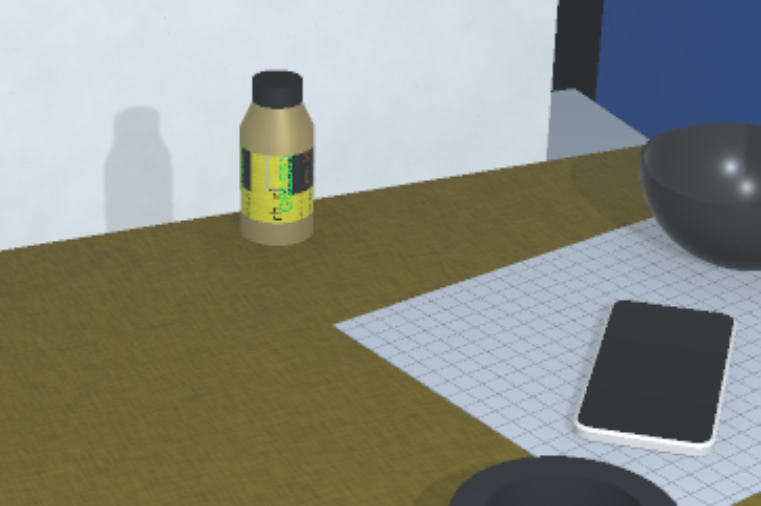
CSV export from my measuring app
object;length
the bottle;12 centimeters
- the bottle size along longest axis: 12 centimeters
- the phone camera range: 118.8 centimeters
